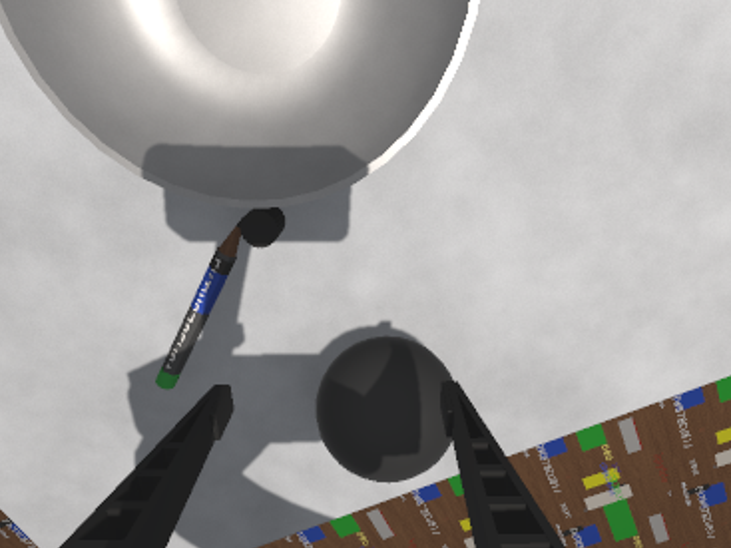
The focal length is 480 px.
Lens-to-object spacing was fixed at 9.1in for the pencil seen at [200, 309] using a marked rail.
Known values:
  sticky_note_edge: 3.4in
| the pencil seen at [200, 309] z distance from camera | 9.1in. |
